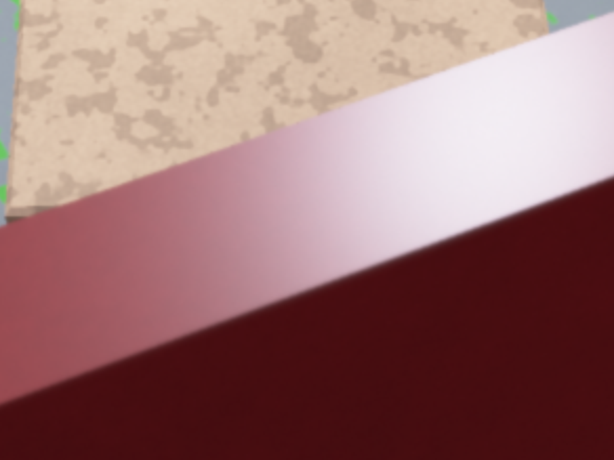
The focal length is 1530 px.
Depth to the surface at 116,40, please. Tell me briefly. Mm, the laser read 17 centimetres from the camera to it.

Seen from the camera, the surface at 116,40 lies at a depth of 17 centimetres.

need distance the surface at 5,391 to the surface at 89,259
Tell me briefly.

The Euclidean distance from the surface at 5,391 to the surface at 89,259 measures 0.8 centimetres.

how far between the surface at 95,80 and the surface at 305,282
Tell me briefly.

Going straight from the surface at 95,80 to the surface at 305,282 covers 9.7 centimetres.

